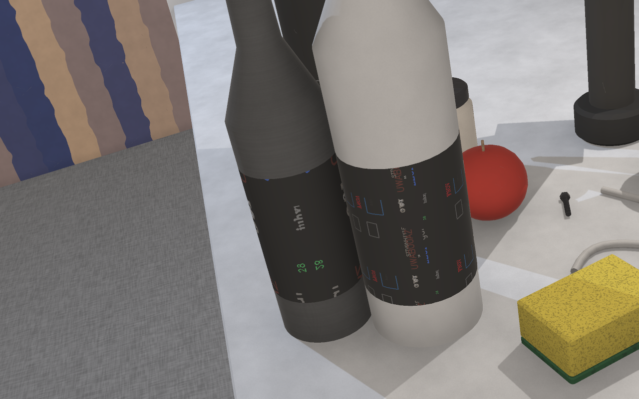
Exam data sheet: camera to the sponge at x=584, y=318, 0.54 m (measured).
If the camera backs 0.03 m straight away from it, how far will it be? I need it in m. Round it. 0.57
